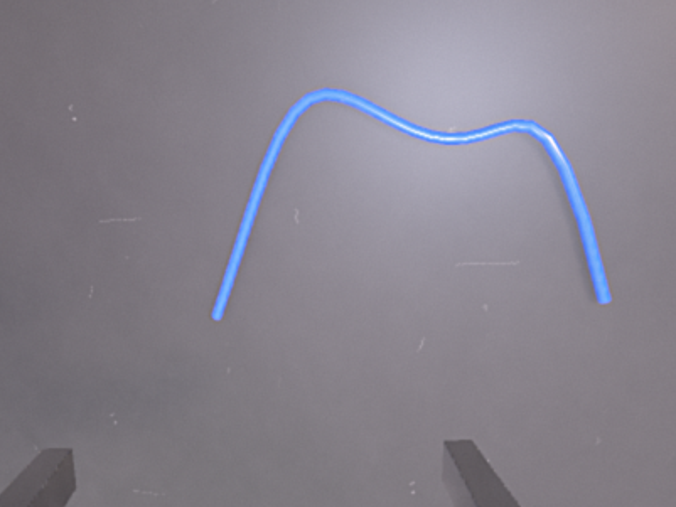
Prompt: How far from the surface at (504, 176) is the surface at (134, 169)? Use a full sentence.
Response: From the surface at (134, 169) to the surface at (504, 176) it is 22.7 centimetres.

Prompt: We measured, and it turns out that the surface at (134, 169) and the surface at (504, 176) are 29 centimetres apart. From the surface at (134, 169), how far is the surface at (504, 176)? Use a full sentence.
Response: The surface at (134, 169) and the surface at (504, 176) are 29 centimetres apart.

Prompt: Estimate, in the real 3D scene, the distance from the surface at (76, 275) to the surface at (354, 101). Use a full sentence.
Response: As the crow flies, the surface at (76, 275) to the surface at (354, 101) is 30.9 centimetres.

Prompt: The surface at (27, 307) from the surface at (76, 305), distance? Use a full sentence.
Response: The straight-line distance between the surface at (27, 307) and the surface at (76, 305) is 6.1 centimetres.

